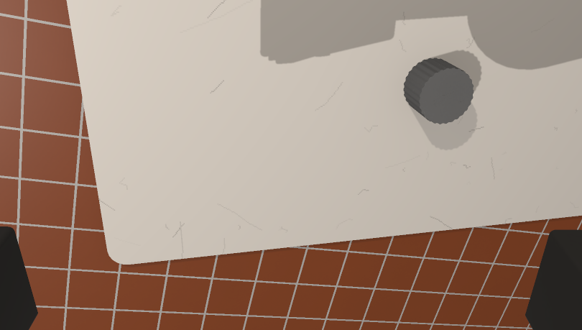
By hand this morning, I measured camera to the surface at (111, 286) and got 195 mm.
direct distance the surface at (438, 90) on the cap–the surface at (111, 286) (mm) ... 135
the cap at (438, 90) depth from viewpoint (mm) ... 172
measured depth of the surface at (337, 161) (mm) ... 190
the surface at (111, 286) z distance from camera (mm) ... 195
